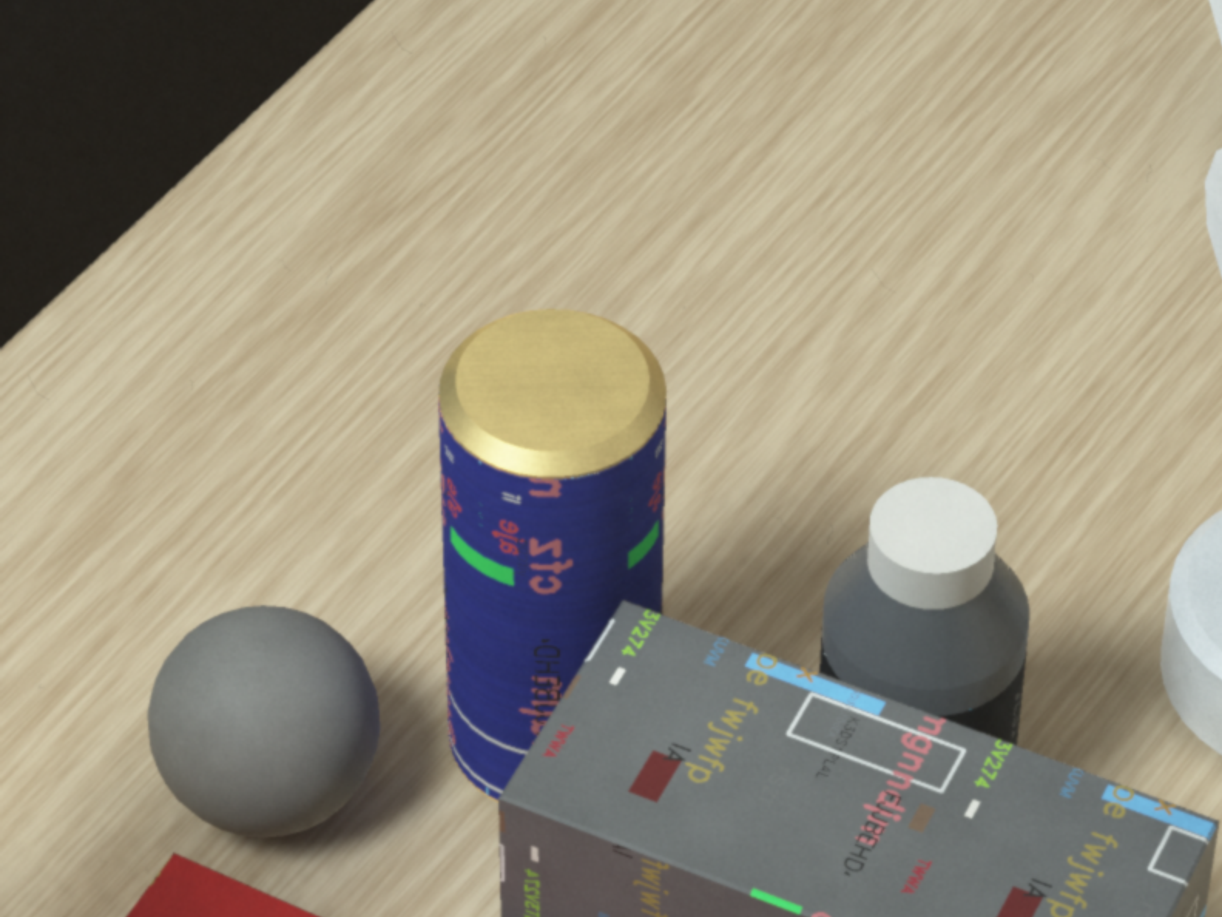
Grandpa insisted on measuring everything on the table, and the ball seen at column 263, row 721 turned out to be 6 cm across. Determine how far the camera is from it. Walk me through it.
Real size = 6.0 cm (as stated)
Endpoints: (148, 731), (379, 710)
Size in the image = sqrt((379 - 148)^2 + (731 - 710)^2) = 232 px
Focal length: about 5030 px
Depth = focal length * real size / size in the image = 5030 * 6.0 / 232 = 130.1 cm
